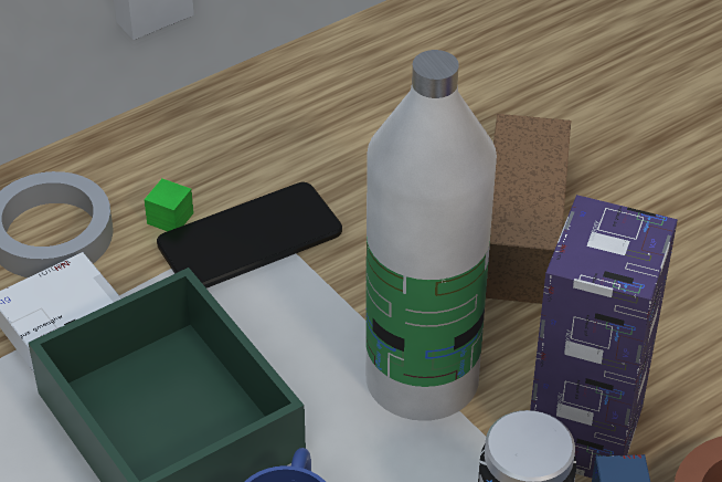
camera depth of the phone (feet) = 4.7
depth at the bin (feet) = 4.3
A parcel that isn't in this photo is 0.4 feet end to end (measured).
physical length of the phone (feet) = 0.5
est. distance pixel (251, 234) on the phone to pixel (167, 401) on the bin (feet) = 0.6
